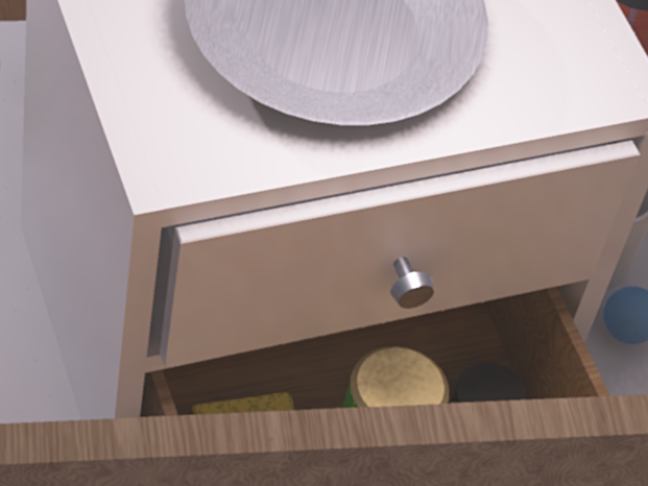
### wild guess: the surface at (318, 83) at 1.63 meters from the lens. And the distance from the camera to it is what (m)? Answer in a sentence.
I'd estimate 1.26 meters.

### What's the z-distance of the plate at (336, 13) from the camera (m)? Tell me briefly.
Close to 1.3 meters.

